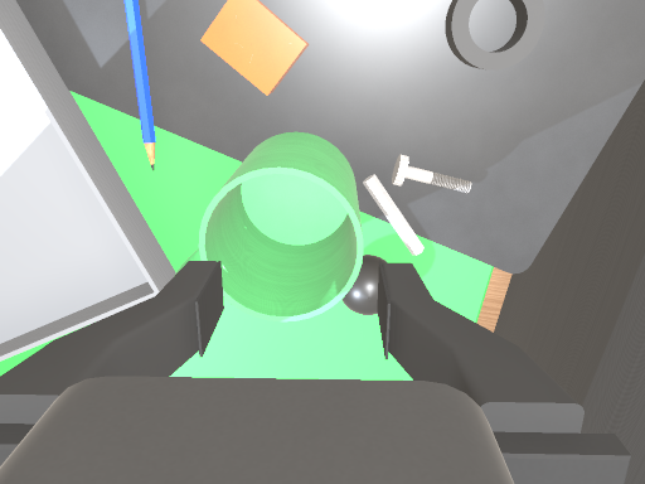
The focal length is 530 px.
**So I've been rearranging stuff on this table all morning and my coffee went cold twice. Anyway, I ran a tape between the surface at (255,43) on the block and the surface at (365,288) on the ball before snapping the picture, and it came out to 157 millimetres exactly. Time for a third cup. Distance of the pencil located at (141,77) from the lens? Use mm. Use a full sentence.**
The distance from the camera to the pencil located at (141,77) is 317 millimetres.

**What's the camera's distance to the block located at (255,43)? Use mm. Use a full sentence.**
The z-distance from the camera to the block located at (255,43) is 288 millimetres.

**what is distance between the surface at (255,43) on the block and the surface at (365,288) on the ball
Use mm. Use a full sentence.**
In the real scene, the surface at (255,43) on the block and the surface at (365,288) on the ball are separated by 157 millimetres, point to point.

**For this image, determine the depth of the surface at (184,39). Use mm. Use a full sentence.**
Measured from the camera, the surface at (184,39) is 316 millimetres away.

